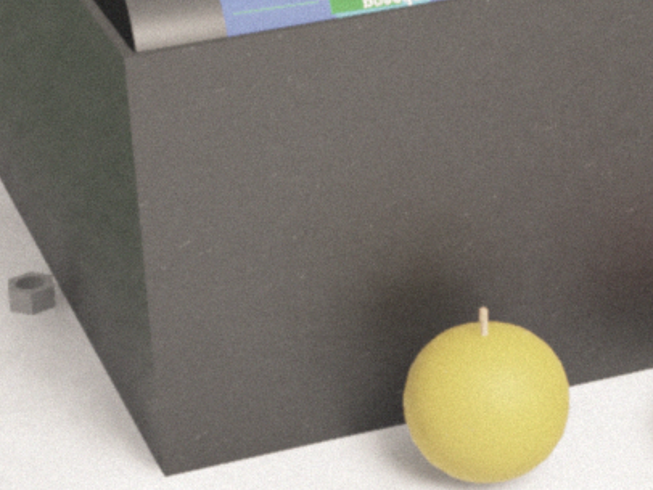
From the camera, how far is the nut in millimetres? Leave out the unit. 1080
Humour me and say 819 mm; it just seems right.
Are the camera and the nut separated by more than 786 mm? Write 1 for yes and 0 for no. 1
